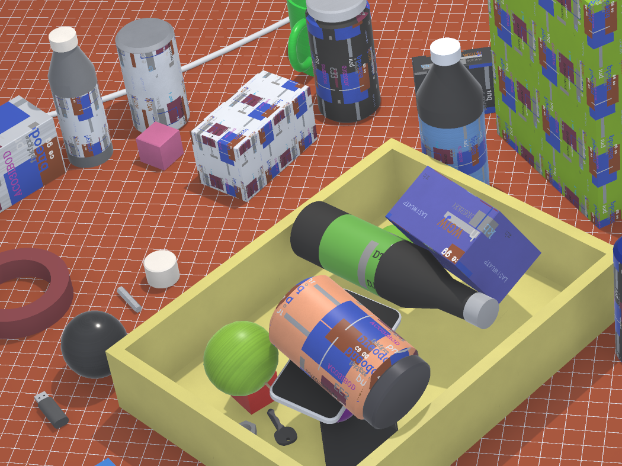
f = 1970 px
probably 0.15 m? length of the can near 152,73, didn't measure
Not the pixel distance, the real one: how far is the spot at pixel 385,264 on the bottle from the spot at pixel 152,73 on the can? Approximately 0.44 m.
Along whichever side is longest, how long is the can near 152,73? Around 0.12 m long.
